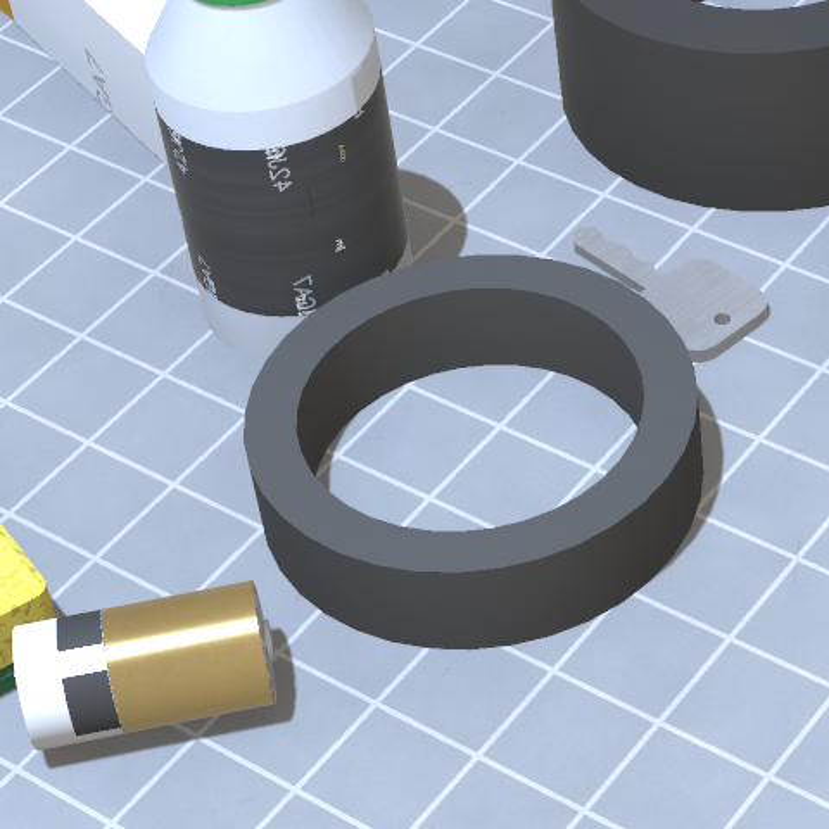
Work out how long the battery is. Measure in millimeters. About 52 mm.
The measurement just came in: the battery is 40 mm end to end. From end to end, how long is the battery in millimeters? 40 mm.
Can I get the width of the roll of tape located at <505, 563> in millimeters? About 74 mm.
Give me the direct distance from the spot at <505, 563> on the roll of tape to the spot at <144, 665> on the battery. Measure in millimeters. About 58 mm.
